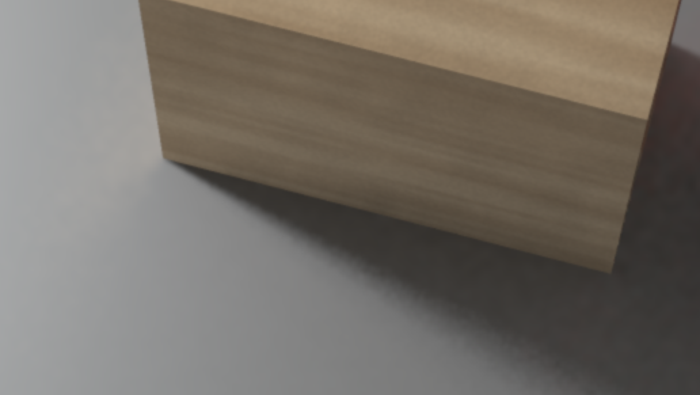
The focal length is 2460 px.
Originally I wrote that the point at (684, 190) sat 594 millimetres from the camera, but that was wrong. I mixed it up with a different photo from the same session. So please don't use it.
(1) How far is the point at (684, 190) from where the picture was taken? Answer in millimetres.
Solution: Around 426 millimetres.
